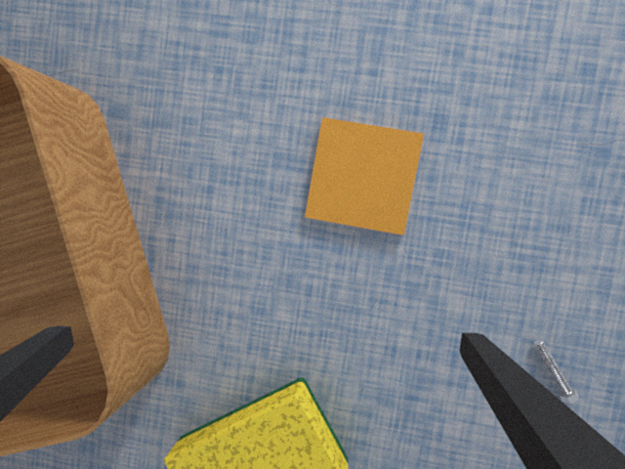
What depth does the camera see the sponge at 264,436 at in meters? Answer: 0.252
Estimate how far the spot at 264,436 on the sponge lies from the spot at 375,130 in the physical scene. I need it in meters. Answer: 0.209
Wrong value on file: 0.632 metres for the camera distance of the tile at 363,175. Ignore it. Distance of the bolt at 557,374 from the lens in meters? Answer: 0.25
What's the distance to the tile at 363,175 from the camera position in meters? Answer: 0.254
